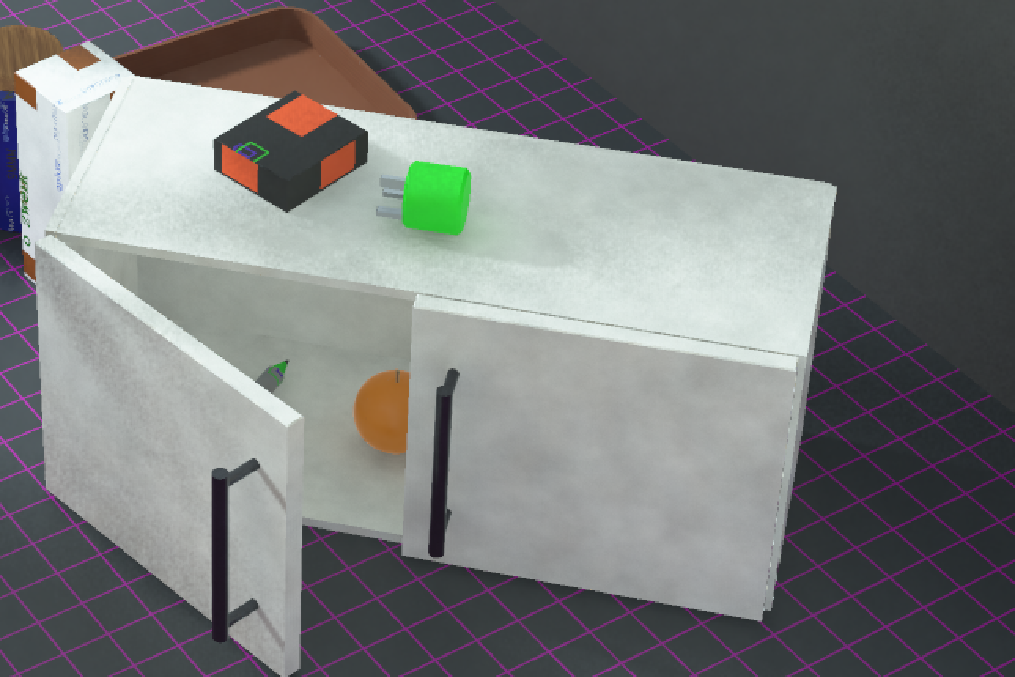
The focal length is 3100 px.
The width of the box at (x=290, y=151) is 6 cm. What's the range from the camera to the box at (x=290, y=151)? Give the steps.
Physical size ≈ 6.0 cm (your figure)
Edge pixels: (238, 183), (342, 118)
Apparent size = √((342 − 238)² + (183 − 118)²) = 123 px
Distance from the camera = focal length × physical size ÷ apparent size = 3100 × 6.0 ÷ 123 = 151.2 cm
